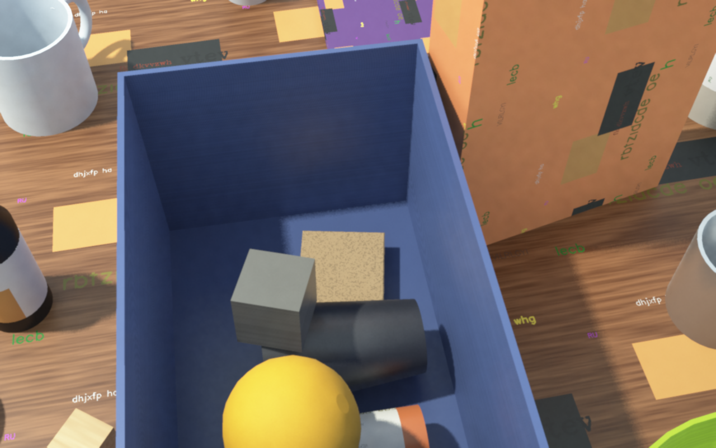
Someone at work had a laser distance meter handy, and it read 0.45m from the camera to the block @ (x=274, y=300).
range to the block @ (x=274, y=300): 0.45m
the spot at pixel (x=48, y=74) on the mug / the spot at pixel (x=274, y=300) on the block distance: 0.28m
